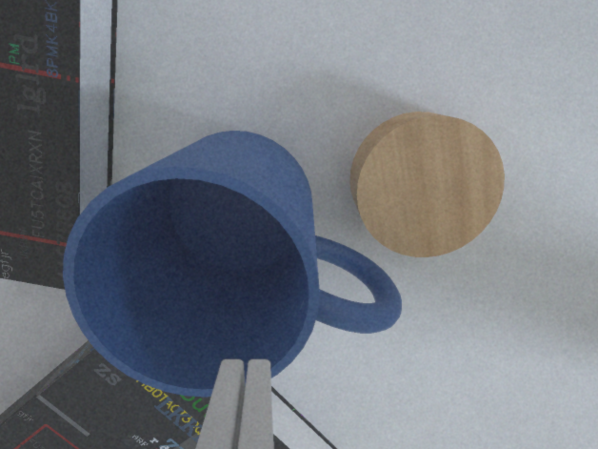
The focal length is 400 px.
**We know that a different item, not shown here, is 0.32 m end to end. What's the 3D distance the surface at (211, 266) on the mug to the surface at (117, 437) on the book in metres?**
0.104 m

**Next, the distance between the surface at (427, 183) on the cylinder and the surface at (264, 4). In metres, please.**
0.101 m

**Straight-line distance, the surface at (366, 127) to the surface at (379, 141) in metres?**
0.027 m

